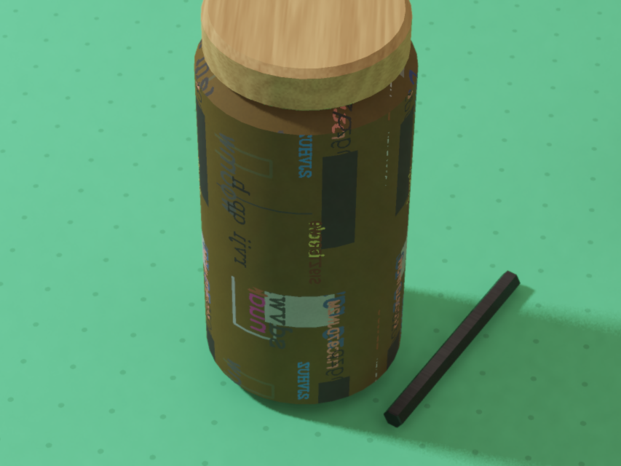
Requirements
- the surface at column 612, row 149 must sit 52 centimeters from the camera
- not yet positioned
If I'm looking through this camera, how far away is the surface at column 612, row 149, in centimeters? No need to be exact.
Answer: 68
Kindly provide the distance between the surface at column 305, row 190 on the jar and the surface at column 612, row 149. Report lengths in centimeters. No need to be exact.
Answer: 20
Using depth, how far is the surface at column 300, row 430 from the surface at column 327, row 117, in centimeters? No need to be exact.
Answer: 12
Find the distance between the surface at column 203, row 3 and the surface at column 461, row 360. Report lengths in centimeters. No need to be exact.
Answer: 16
